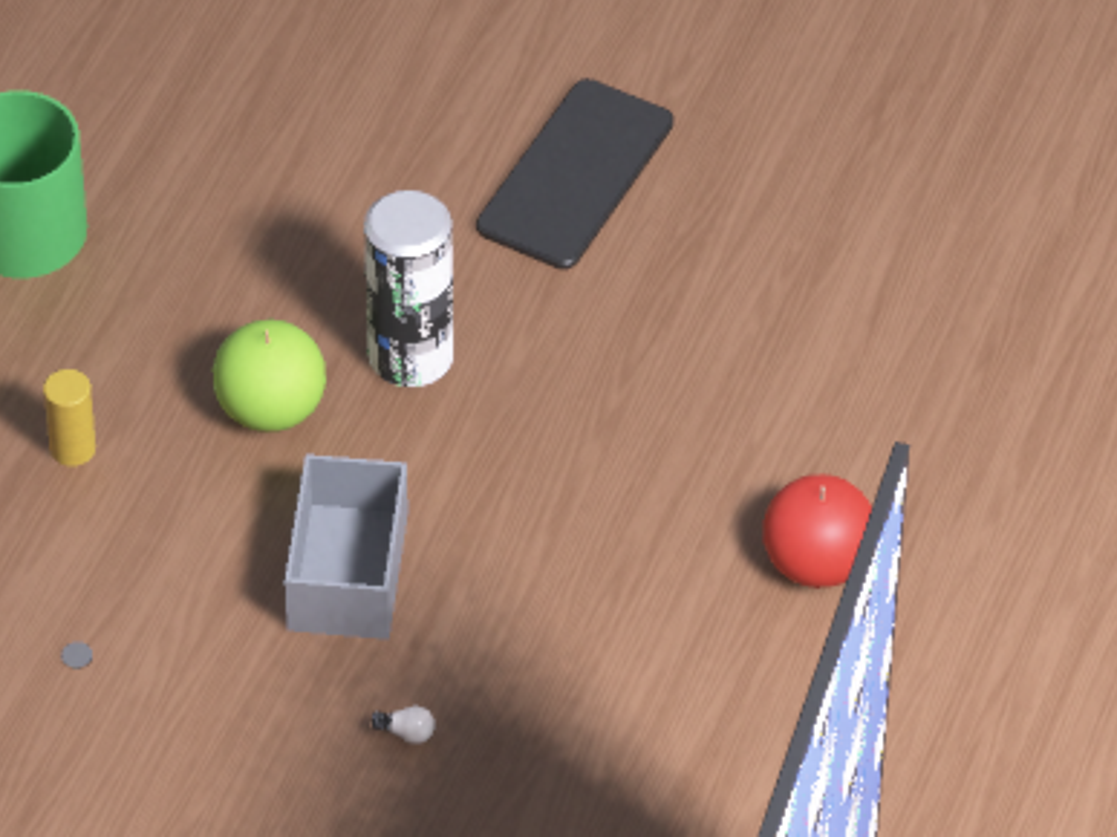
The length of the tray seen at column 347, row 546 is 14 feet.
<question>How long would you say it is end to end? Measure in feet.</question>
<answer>Roughly 0.4 feet. The 14 feet figure must have the wrong number or unit.</answer>
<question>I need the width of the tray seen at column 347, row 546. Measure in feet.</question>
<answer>0.2 feet</answer>
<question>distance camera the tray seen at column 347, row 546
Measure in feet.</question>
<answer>11.2 feet</answer>
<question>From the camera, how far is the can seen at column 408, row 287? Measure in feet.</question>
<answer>11.2 feet</answer>
